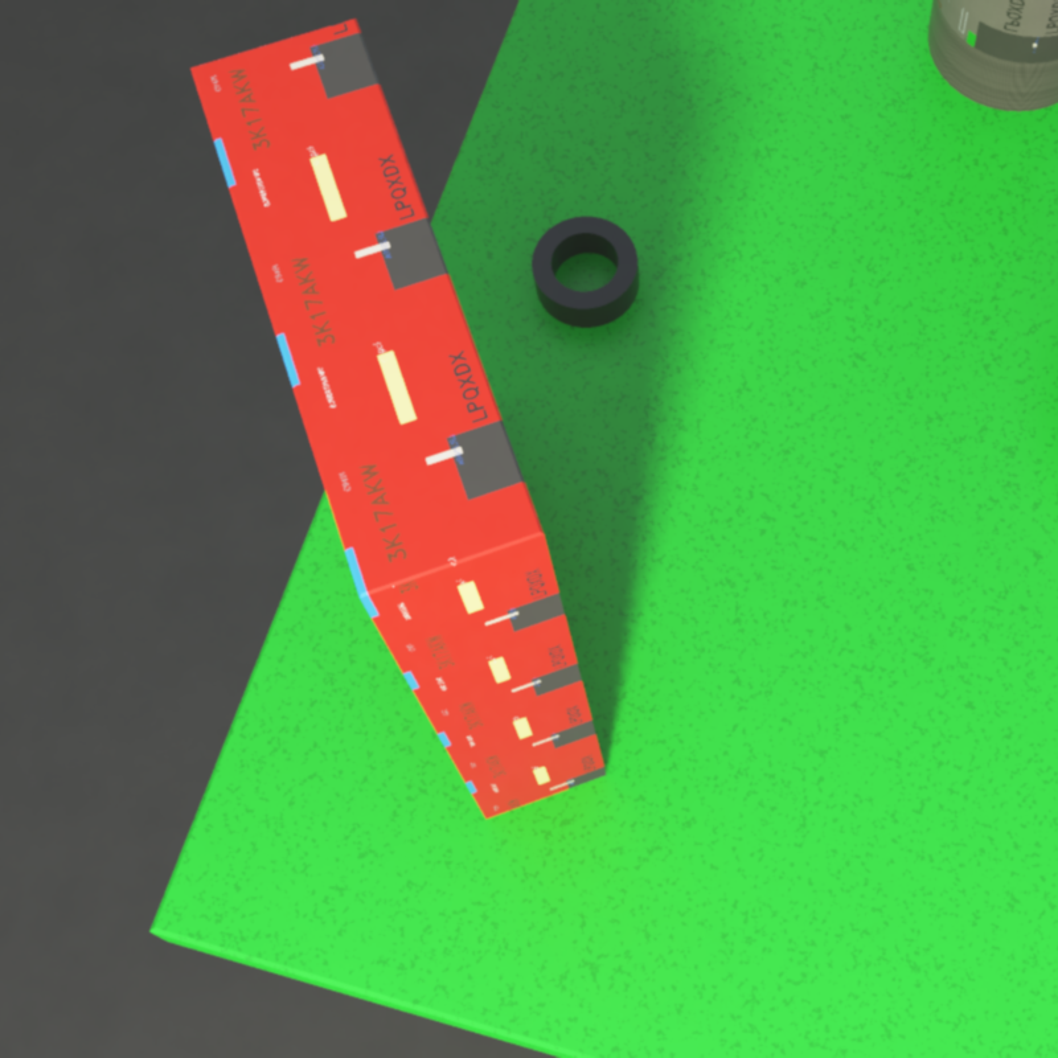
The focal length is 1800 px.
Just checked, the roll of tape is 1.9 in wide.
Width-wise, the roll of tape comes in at 1.9 in.
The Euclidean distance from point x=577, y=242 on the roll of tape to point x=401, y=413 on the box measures 13.6 in.
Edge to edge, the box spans 2.1 in.
